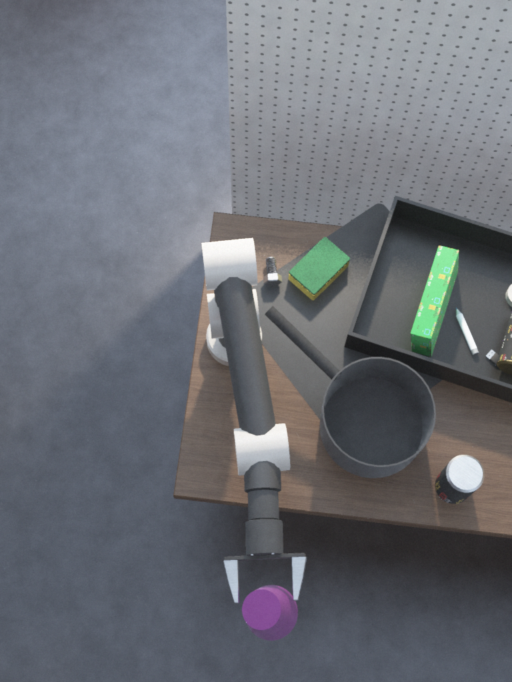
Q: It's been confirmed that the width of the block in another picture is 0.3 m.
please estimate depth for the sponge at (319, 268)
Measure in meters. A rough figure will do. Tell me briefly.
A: Maybe 2 m.
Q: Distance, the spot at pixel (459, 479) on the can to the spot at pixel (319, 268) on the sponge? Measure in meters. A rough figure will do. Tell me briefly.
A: The distance is about 0.5 m.
